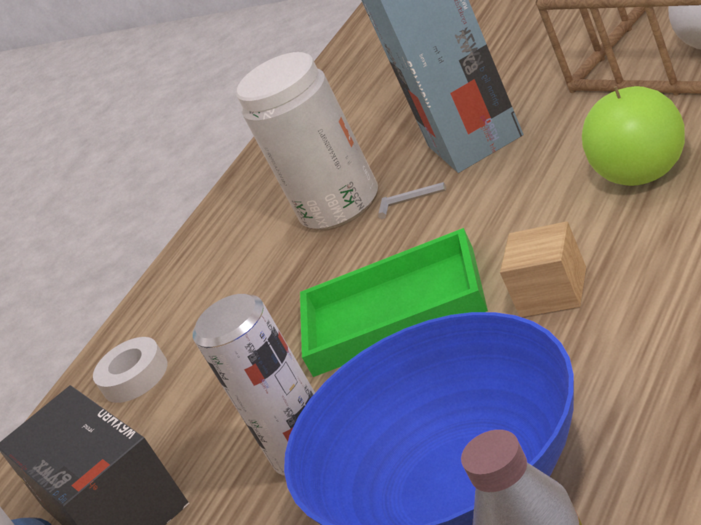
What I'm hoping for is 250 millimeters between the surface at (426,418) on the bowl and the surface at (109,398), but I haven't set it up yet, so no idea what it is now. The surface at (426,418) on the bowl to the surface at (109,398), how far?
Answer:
Approx. 329 millimeters.
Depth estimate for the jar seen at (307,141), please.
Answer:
Approx. 1156 millimeters.
